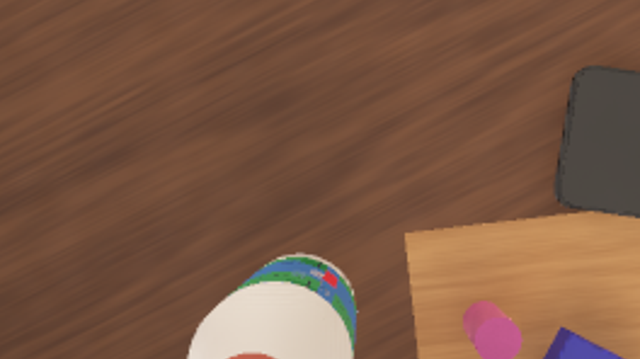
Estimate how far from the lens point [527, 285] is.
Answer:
About 40.1 cm.
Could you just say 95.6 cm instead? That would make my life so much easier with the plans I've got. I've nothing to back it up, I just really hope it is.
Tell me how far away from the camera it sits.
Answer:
About 40.1 cm.
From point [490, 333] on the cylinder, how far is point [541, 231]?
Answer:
About 7.1 cm.
